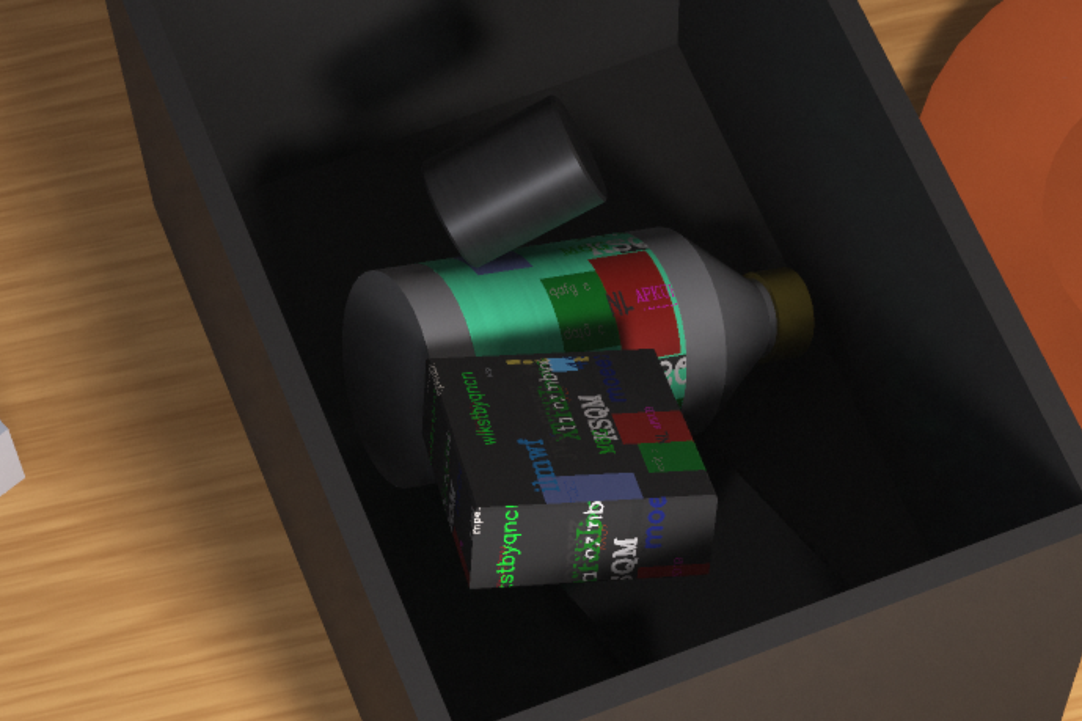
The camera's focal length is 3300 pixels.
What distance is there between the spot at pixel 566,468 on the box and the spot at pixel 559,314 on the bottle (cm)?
I get 9 cm.
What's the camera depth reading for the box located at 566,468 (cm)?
It's roughly 93.8 cm from the lens.
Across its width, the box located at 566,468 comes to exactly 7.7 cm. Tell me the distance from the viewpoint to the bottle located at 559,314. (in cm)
Depth: 101 cm.
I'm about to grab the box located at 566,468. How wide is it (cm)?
7.7 cm wide.
